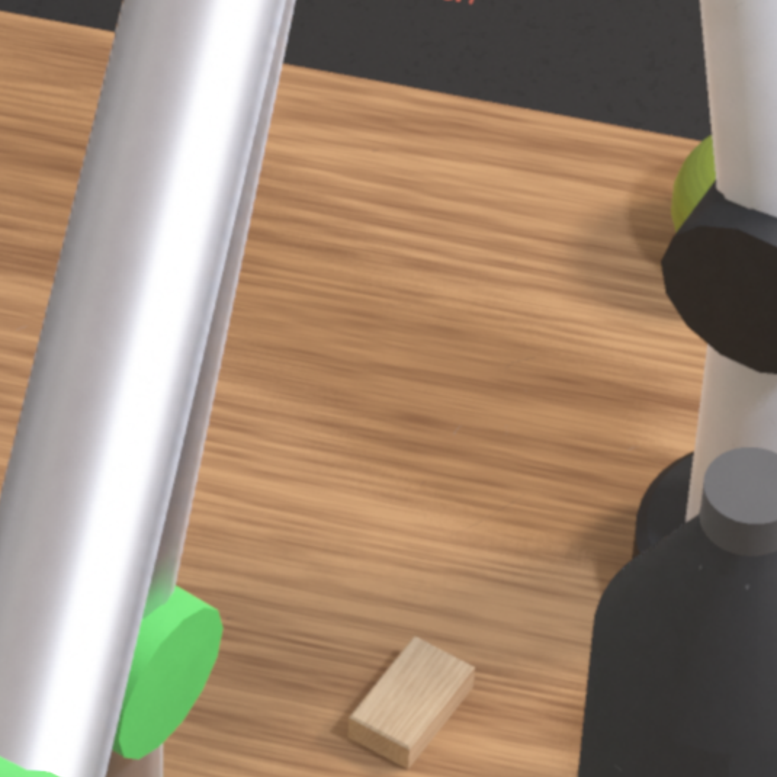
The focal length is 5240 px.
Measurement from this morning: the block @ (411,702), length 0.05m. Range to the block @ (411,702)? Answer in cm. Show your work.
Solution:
Physical size = 5.0 cm (from the question)
Endpoints: (373, 750), (448, 654)
Size in pixels = sqrt((448 - 373)^2 + (750 - 654)^2) = 122 px
Distance = focal length * physical size / size in pixels = 5240 * 5.0 / 122 = 214.8 cm
